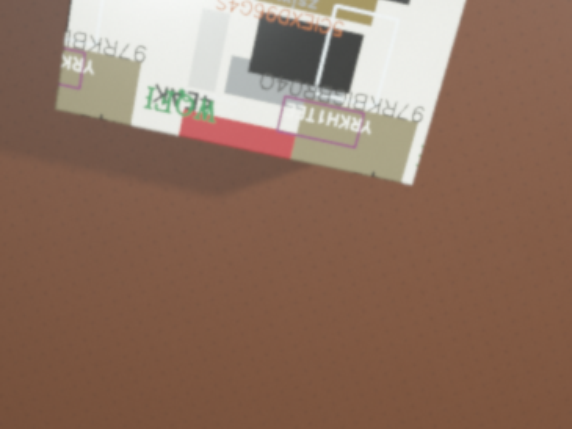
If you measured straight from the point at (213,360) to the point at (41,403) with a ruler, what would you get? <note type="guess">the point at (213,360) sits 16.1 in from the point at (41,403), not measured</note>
4 in
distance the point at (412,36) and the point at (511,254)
6.4 in
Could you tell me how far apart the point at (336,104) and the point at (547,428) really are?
10.1 in
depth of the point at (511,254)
16.1 in
